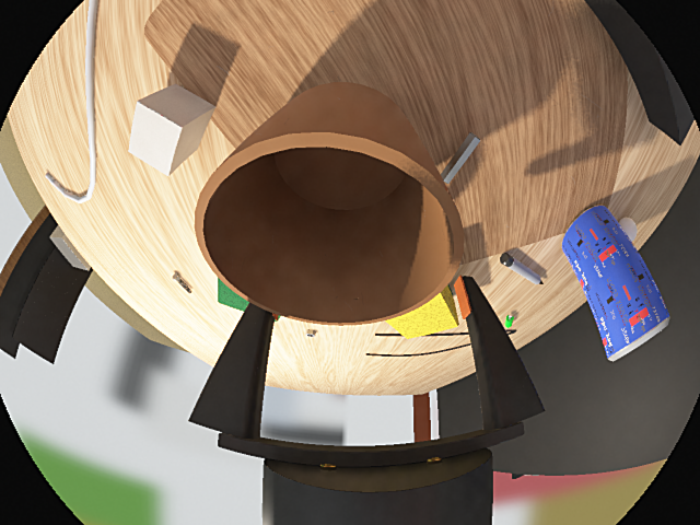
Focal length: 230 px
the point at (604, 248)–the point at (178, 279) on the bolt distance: 41.6 centimeters.
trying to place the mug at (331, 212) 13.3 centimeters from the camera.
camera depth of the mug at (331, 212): 14.4 centimeters.
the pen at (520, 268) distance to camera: 17.5 centimeters.
